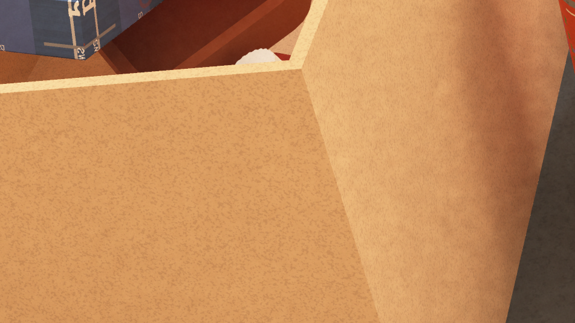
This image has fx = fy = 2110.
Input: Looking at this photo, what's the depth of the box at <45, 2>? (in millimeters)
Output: 892 mm
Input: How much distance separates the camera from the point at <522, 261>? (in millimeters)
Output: 901 mm
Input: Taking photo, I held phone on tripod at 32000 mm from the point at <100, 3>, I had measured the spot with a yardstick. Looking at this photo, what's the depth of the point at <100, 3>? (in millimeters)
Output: Roughly 902 mm. The 32000 mm figure must have the wrong number or unit.
